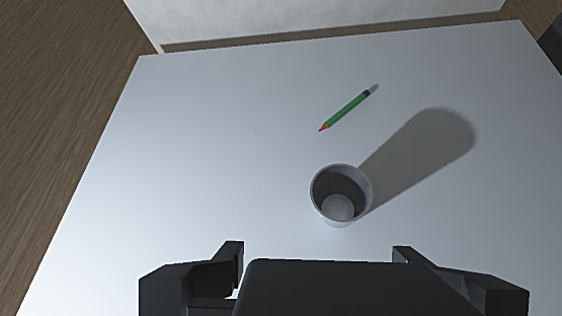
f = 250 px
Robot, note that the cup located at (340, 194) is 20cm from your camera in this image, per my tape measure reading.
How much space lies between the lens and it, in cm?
20cm

